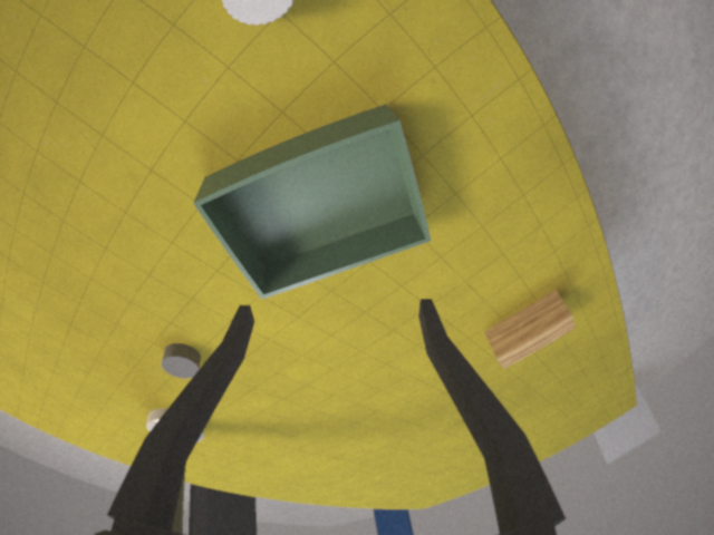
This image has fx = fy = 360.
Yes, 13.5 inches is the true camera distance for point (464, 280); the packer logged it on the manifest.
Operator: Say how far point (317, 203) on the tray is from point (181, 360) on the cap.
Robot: 8.9 inches
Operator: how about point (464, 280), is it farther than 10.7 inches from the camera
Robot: yes
